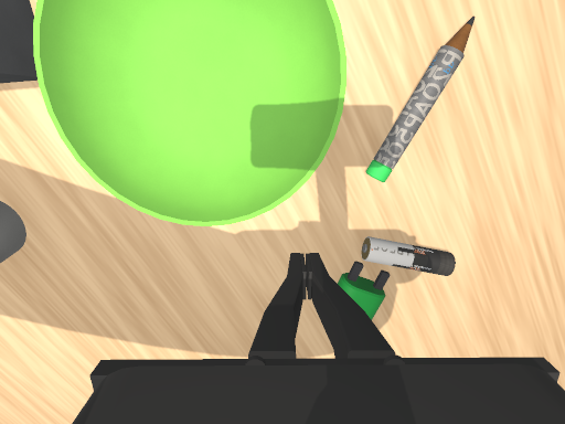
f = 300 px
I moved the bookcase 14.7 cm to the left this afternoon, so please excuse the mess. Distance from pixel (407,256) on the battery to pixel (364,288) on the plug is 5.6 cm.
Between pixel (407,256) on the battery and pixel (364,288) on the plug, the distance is 5.6 cm.
